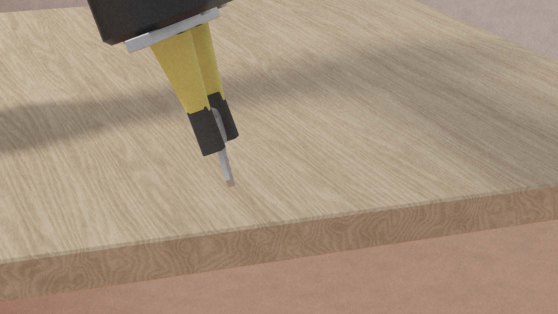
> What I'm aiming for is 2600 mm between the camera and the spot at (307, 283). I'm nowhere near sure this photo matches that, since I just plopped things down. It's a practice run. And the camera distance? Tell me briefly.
About 2730 mm from the camera.
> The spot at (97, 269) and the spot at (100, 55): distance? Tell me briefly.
approx 524 mm
